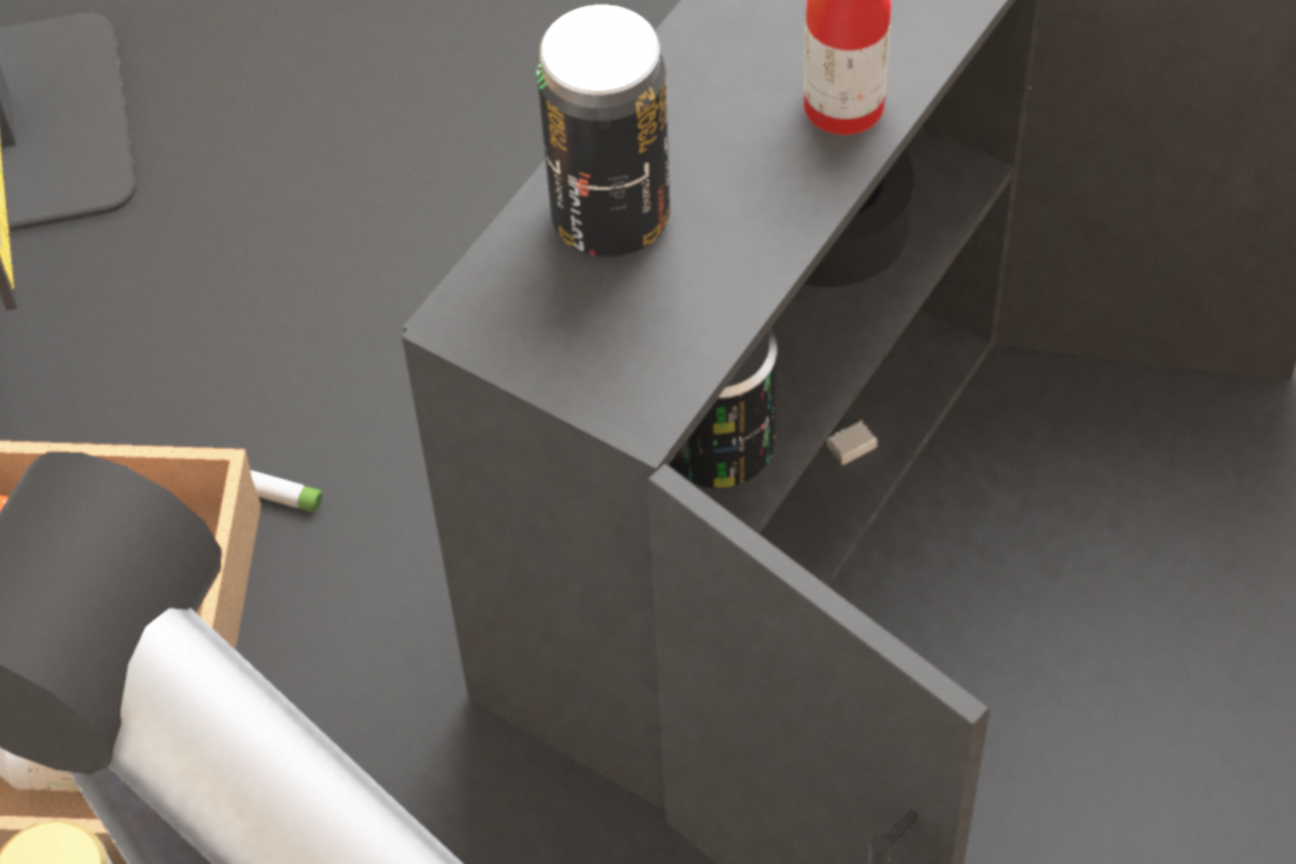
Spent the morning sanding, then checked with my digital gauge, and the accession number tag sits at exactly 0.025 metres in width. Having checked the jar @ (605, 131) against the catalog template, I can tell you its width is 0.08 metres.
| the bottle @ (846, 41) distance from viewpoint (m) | 1.7 |
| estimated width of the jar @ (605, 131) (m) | 0.08 |
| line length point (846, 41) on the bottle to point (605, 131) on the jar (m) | 0.2 |
